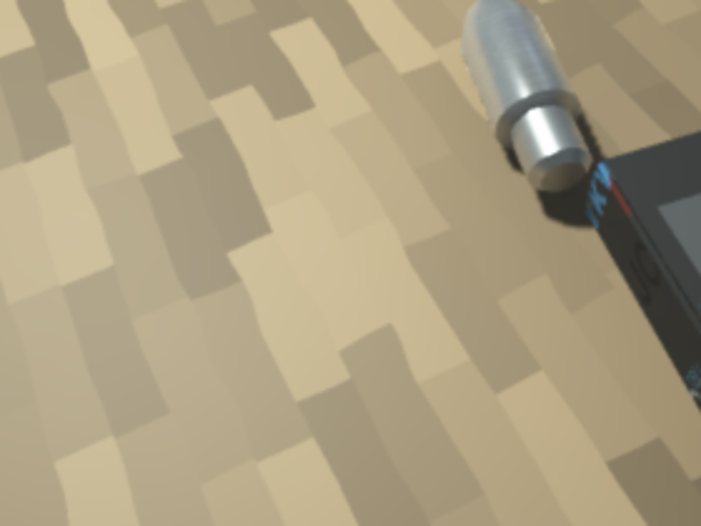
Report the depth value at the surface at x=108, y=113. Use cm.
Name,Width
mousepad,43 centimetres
18 centimetres.
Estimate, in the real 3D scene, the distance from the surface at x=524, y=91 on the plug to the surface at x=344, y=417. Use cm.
7 centimetres.
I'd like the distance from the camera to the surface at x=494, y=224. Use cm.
16 centimetres.
